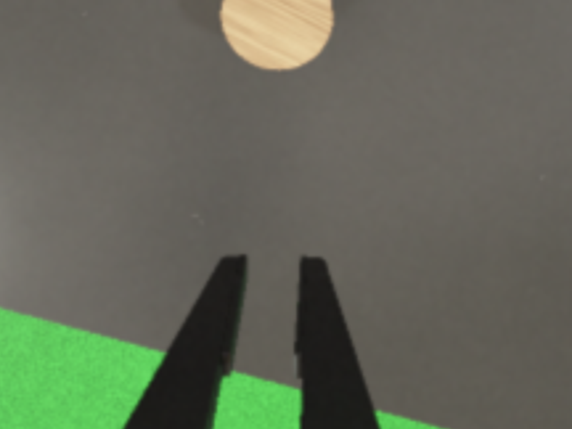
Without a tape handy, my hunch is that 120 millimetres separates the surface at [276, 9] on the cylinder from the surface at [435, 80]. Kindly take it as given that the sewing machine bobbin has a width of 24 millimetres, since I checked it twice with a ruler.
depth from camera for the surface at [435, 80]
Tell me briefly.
Approximately 330 millimetres.
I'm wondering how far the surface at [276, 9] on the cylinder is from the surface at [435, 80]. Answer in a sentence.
I'd say 91 millimetres.
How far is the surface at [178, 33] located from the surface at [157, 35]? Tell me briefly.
Close to 10 millimetres.
